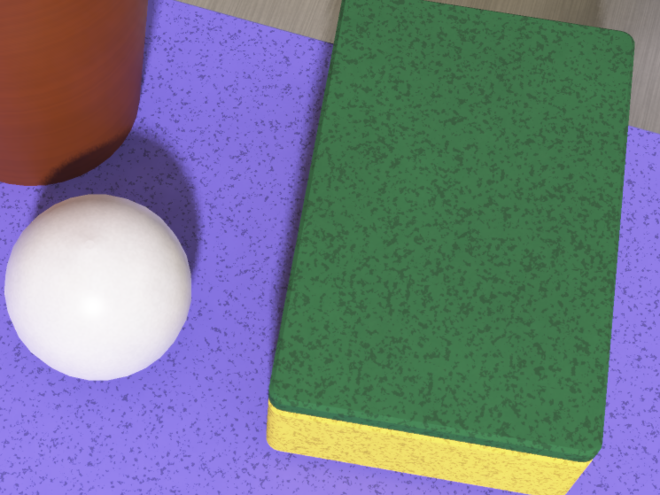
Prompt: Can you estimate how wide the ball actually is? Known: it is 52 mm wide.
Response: The span of the ball from edge to edge is 52 mm.

